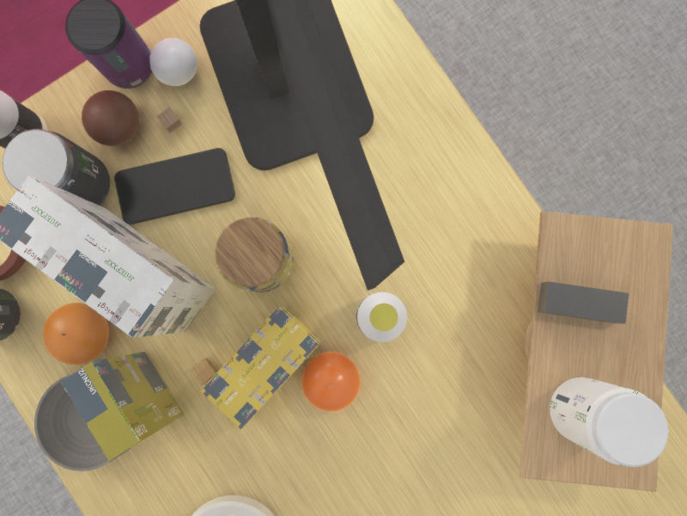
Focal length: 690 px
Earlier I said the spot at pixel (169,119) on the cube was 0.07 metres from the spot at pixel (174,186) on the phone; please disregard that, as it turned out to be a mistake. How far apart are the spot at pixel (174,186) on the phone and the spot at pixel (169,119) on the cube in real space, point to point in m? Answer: about 0.081 metres
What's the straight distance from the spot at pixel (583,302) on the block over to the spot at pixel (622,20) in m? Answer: about 1.243 metres
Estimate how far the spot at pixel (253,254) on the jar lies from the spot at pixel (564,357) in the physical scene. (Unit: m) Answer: about 0.351 metres
